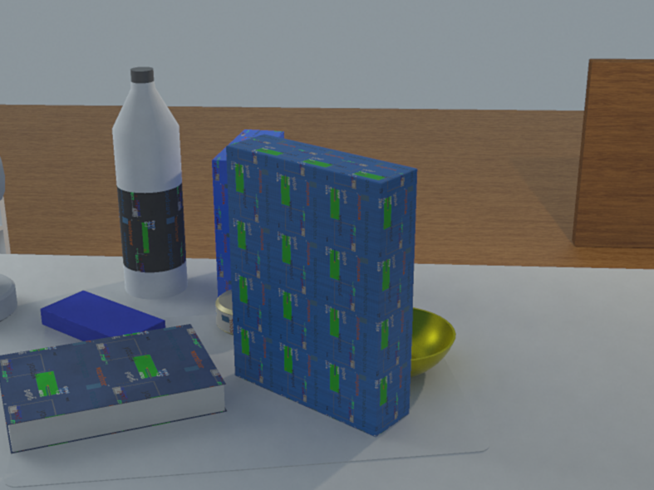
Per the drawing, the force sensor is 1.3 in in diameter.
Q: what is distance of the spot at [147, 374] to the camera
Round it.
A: 43 in
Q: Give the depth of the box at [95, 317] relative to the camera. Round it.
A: 49 in
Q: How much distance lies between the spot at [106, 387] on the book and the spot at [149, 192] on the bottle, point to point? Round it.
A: 13 in
